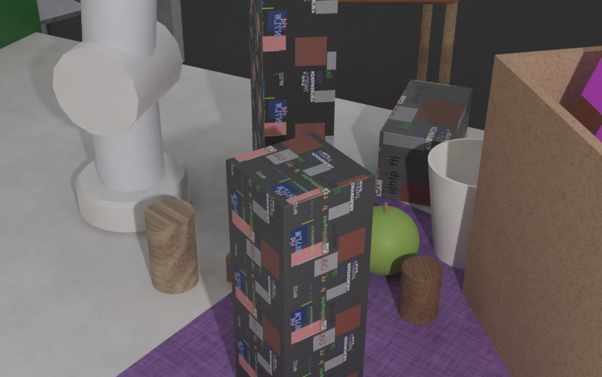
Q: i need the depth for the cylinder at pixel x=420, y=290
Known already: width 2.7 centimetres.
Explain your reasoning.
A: Real size = 2.7 cm (your figure)
Edge pixels: (399, 288), (440, 292)
Size in pixels = sqrt((440 - 399)^2 + (292 - 288)^2) = 41 px
Focal length ≈ 820 px
Depth = focal length * real size / size in pixels = 820 * 2.7 / 41 = 54.0 cm
